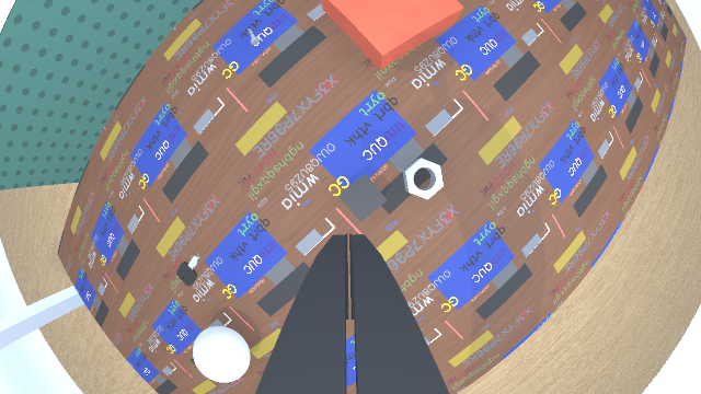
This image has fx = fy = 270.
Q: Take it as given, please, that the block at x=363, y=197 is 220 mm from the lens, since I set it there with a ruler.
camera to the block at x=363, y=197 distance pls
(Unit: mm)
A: 220 mm.
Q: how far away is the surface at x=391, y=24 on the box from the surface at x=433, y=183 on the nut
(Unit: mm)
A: About 147 mm.
